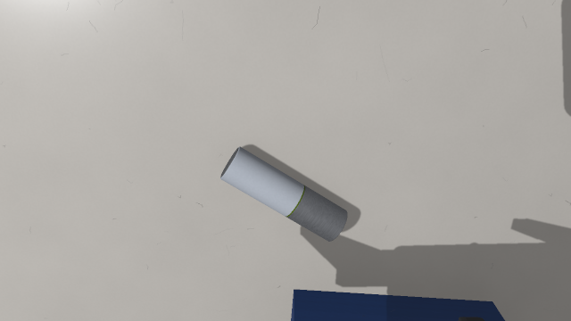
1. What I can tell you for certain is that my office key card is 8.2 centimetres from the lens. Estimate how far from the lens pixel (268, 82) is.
around 15.5 centimetres
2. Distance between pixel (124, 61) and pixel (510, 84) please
around 14.1 centimetres
